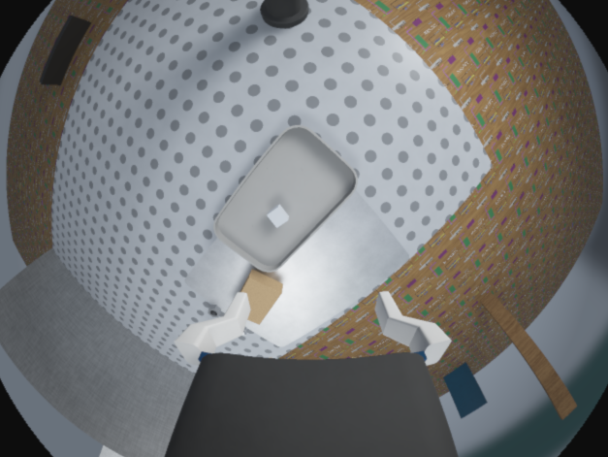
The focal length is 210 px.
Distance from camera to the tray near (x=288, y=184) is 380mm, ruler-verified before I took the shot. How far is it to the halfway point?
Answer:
190mm.
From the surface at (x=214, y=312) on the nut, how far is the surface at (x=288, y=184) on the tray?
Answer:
393mm.
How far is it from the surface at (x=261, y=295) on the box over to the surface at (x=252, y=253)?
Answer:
94mm.
